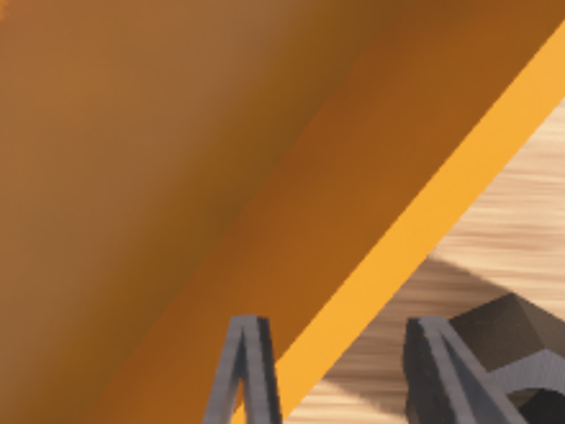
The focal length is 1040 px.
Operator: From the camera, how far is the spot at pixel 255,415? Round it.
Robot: 11 cm
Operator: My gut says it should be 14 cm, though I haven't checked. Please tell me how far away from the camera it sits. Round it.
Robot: 11 cm
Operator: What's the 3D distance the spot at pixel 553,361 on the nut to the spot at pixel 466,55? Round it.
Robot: 8 cm
